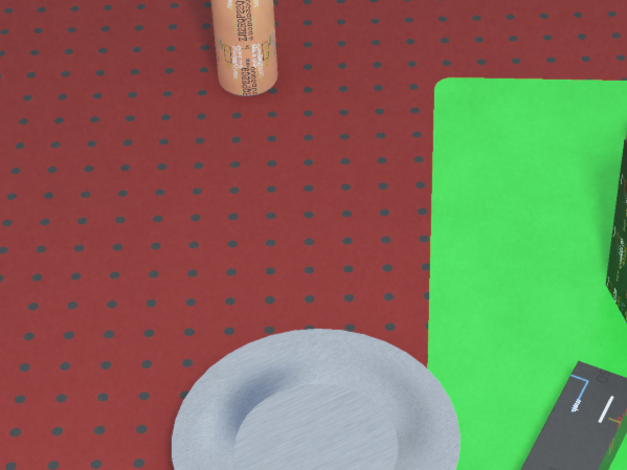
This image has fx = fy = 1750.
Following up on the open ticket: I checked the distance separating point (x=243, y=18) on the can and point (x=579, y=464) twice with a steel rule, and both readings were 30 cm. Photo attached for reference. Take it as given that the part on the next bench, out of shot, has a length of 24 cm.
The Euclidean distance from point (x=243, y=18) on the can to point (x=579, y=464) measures 30 cm.
